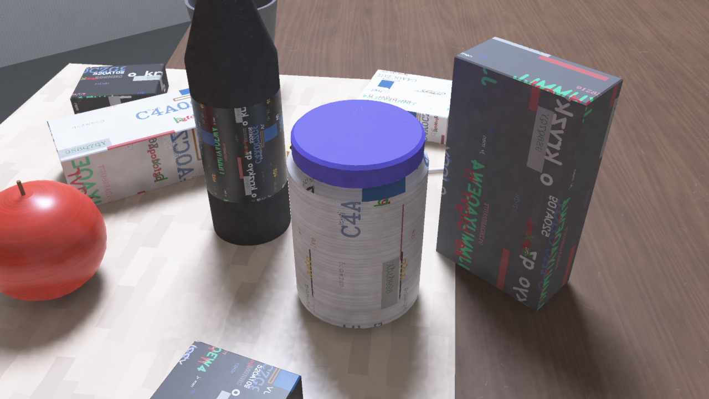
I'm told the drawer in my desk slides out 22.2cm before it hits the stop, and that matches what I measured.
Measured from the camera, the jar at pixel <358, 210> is 34.5cm away.
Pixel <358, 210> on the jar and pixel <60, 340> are 21.2cm apart.
